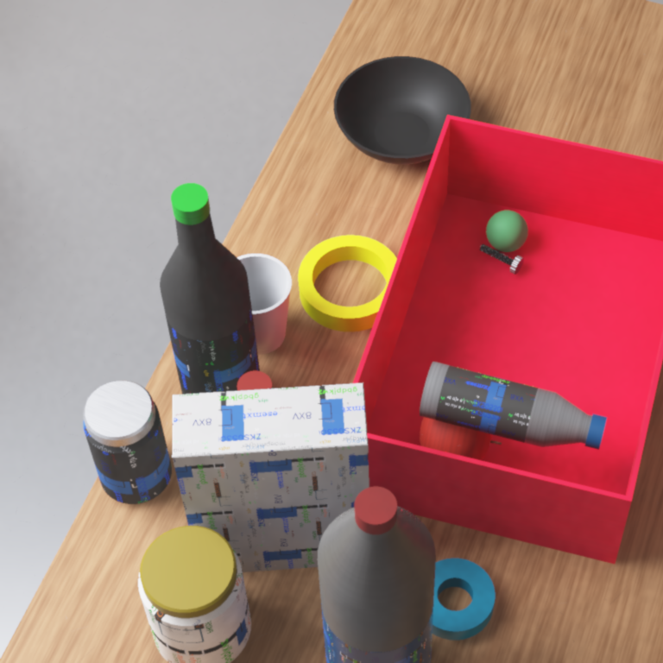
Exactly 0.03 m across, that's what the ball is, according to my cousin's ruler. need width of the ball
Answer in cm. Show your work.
True size = 3.0 cm (your figure)
Answer: 3.0 cm
